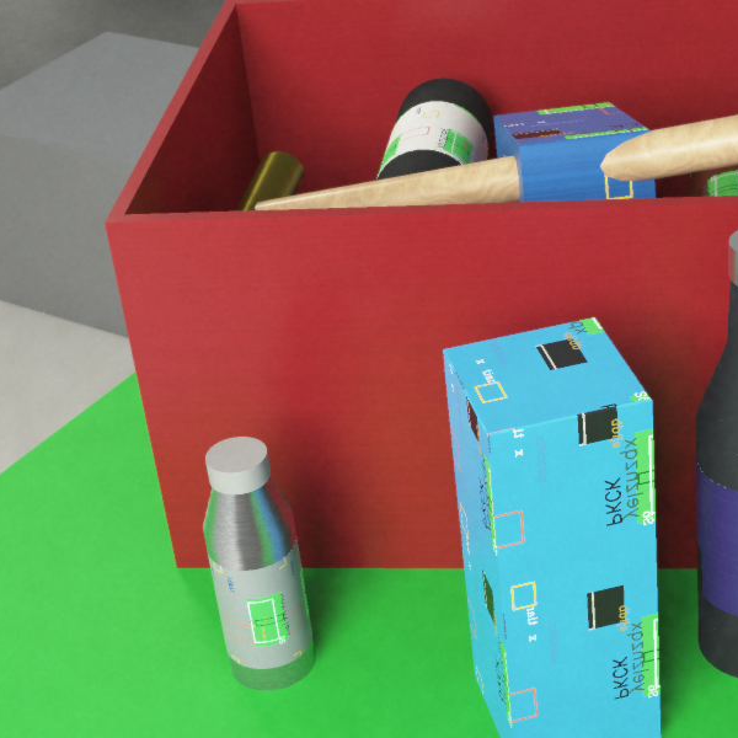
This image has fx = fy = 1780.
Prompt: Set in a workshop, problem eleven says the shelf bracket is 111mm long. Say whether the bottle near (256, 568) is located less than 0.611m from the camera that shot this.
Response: no

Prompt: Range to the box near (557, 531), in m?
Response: roughly 0.771m

